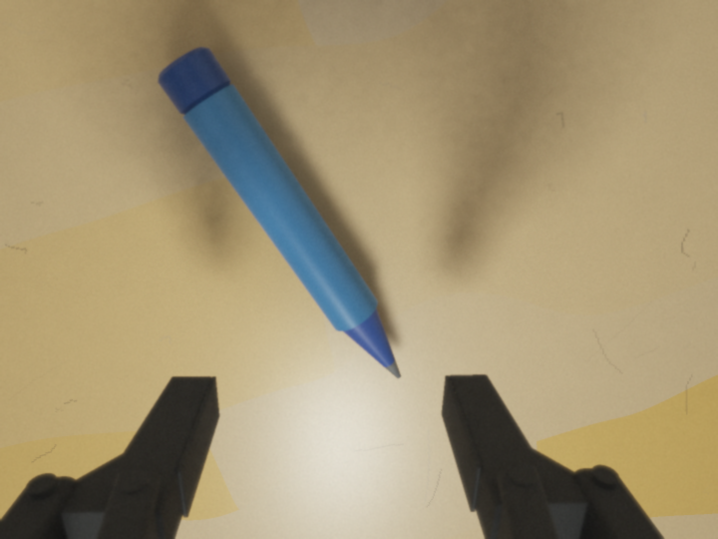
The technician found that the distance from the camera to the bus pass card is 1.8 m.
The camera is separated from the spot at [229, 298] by 0.148 m.
